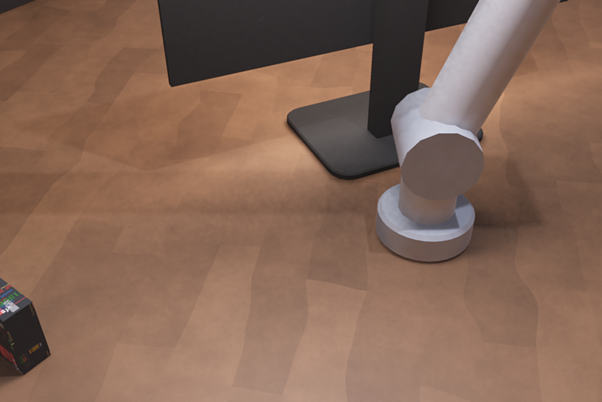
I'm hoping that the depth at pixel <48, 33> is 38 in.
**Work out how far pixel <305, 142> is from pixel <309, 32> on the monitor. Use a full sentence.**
The distance from pixel <309, 32> on the monitor to pixel <305, 142> is 6 in.

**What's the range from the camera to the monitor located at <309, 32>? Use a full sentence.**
The camera is separated from the monitor located at <309, 32> by 29.8 in.

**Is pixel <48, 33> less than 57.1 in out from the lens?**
yes

